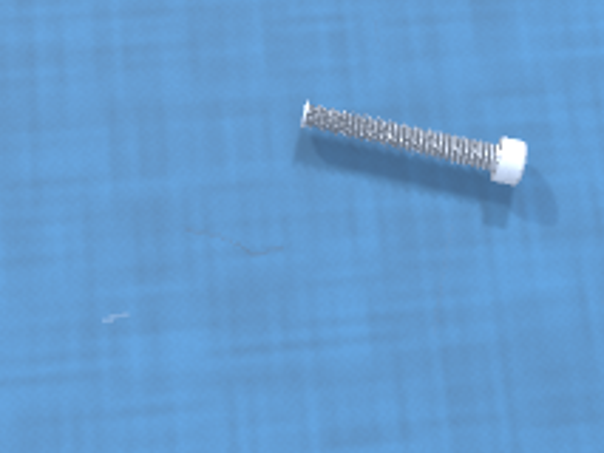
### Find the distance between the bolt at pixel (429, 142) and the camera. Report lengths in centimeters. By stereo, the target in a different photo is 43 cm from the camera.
about 21 cm

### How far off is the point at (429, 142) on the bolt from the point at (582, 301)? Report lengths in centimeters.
about 3.8 cm

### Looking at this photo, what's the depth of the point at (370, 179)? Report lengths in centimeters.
about 21.4 cm

